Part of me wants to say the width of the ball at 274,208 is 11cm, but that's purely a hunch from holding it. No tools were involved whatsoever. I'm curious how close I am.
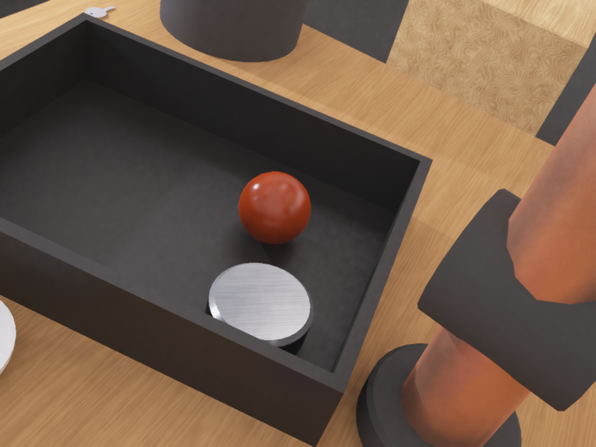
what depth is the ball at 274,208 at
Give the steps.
Real size ≈ 6.5 cm
Edge pixels: (238, 207), (310, 207)
Size in the image = 310 − 238 = 72 px
Focal length ≈ 640 px
Depth = focal length × real size / size in the image = 640 × 6.5 / 72 = 57.8 cm
